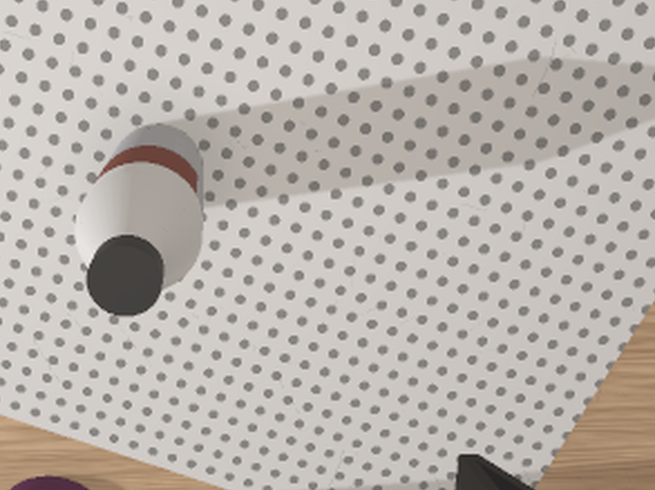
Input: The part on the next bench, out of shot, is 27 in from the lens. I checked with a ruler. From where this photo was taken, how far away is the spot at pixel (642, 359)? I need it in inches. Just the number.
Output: 21.1
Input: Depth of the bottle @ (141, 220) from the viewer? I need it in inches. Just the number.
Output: 10.7
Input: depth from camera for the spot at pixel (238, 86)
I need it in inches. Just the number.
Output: 16.4
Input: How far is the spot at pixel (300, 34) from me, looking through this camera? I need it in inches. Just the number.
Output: 16.3
